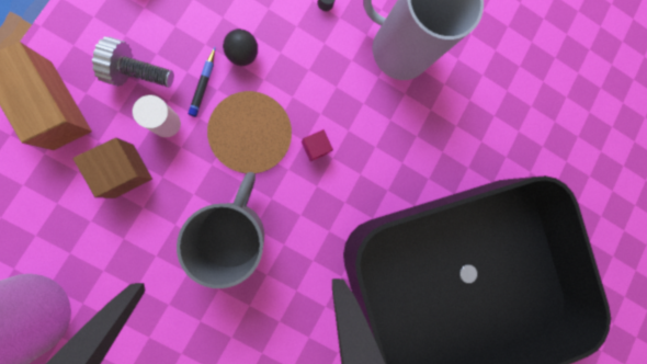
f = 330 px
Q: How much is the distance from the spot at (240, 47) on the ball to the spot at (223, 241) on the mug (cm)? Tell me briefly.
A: Just about 21.6 cm.
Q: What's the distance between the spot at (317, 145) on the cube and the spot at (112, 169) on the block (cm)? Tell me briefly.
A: Around 21.1 cm, point to point.
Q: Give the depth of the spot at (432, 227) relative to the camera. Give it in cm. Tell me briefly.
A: About 41.7 cm from the camera.
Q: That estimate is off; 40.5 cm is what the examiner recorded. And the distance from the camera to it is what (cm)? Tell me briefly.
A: 40.5 cm from the camera.
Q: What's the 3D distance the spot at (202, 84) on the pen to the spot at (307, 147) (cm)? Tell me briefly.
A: 13.6 cm
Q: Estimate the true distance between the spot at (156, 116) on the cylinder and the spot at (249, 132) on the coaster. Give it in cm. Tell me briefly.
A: Straight line: 9.7 cm.
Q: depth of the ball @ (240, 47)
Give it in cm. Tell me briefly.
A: The camera is 34.6 cm from the ball @ (240, 47).
